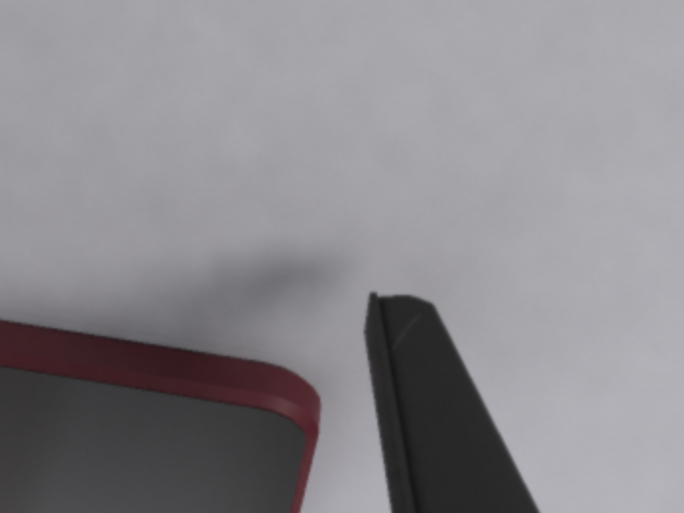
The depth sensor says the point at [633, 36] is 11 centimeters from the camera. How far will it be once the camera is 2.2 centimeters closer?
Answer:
8.8 centimeters
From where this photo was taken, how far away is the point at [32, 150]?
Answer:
13 centimeters
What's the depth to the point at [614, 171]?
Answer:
12.6 centimeters
